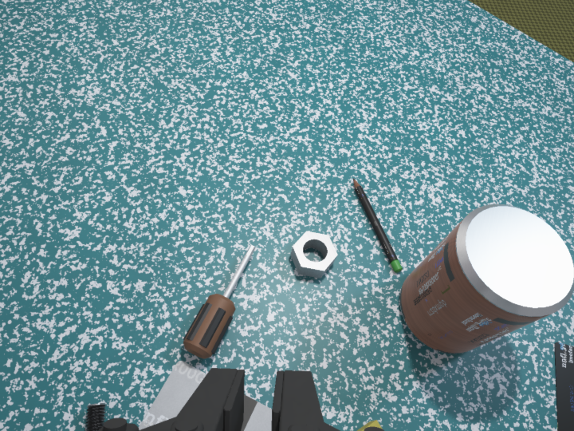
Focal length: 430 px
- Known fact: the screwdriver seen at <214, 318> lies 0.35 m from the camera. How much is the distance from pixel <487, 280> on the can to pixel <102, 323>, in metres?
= 0.305
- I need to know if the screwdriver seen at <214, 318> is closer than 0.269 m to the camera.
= no
